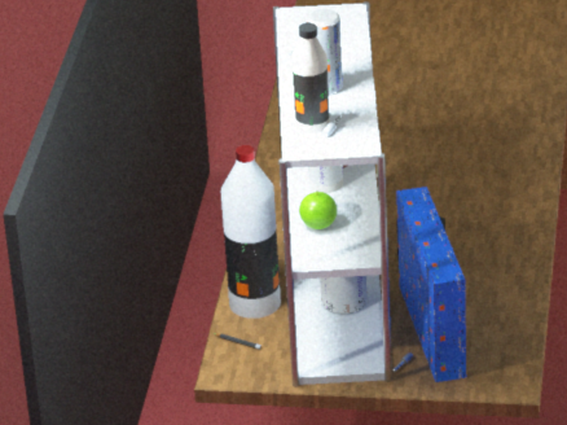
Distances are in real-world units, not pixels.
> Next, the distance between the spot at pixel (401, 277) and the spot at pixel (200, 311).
1.12m
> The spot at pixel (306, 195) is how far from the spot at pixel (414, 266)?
0.22m
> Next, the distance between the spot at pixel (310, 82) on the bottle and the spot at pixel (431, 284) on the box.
0.39m
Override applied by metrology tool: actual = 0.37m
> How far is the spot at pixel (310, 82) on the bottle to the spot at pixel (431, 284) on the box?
0.37m
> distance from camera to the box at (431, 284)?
4.09m
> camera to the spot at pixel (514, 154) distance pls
4.69m
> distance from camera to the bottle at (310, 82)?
3.96m
